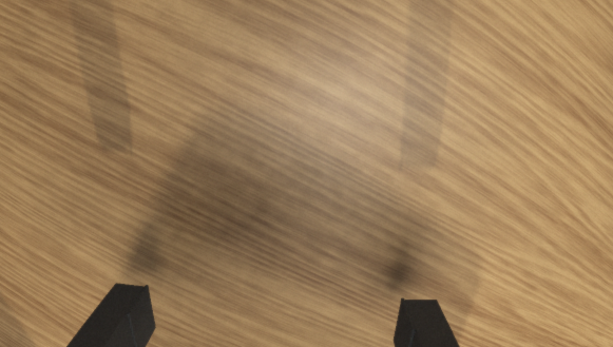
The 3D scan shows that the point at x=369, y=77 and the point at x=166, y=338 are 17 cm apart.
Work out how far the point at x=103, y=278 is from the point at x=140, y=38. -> 12.3 cm
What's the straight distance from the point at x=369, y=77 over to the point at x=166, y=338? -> 17 cm
